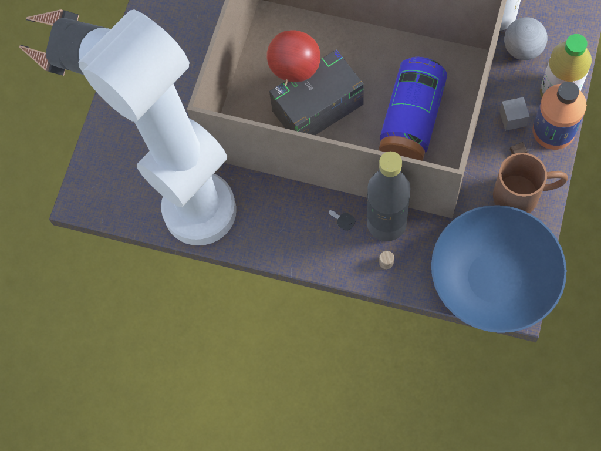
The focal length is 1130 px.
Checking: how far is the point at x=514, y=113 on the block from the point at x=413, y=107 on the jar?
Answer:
0.16 m
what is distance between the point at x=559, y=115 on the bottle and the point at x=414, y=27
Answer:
0.29 m
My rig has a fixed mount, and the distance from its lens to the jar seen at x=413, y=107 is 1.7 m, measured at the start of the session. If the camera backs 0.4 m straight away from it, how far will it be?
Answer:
2.1 m
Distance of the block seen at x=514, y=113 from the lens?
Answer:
1.74 m
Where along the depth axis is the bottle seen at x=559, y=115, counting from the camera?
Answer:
1.66 m
